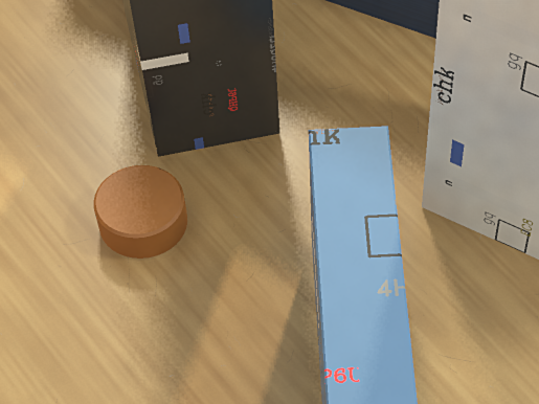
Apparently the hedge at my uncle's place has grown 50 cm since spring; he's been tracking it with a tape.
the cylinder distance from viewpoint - 66 cm.
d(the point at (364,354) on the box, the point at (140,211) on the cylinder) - 17 cm.
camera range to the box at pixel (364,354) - 54 cm.
